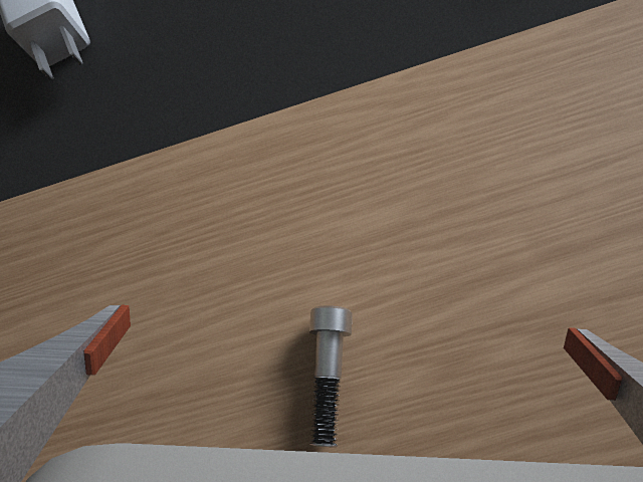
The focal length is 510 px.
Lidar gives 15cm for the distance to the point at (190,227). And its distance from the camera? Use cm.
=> 15
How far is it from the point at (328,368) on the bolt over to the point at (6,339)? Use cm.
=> 10
